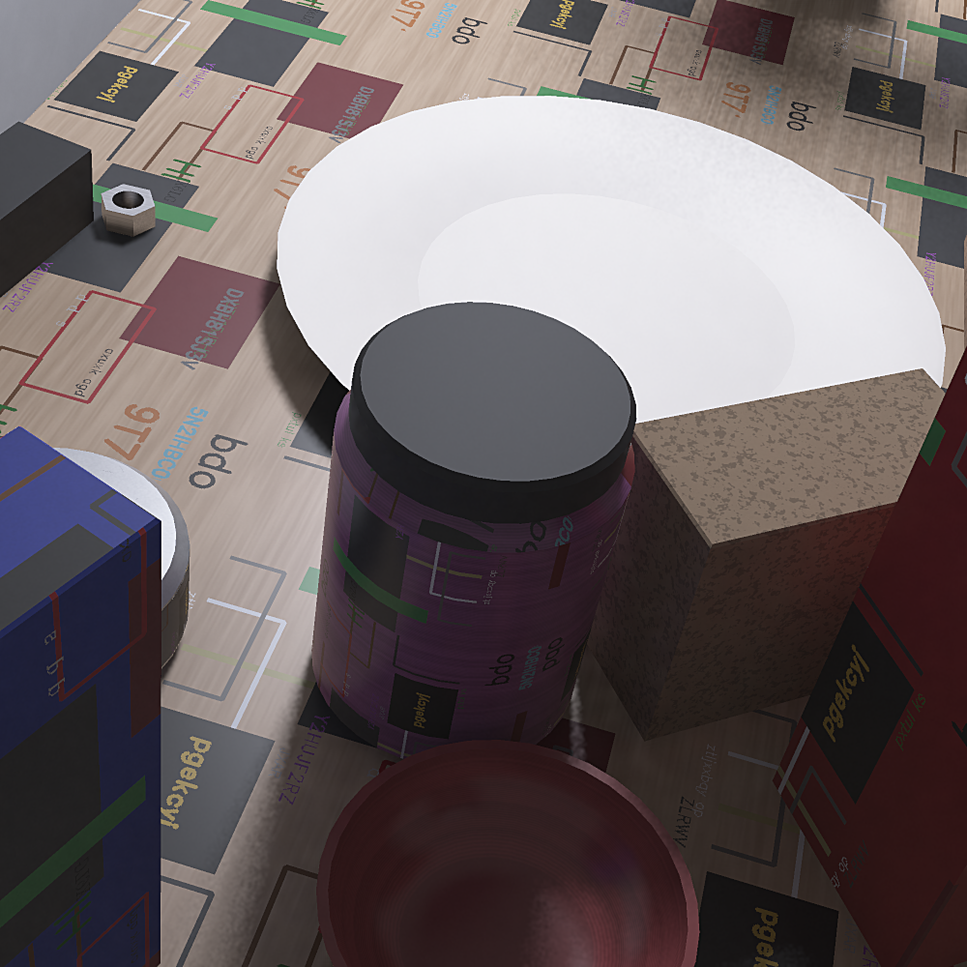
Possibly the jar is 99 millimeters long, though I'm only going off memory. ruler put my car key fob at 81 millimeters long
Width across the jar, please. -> Around 79 millimeters
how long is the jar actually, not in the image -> Around 124 millimeters
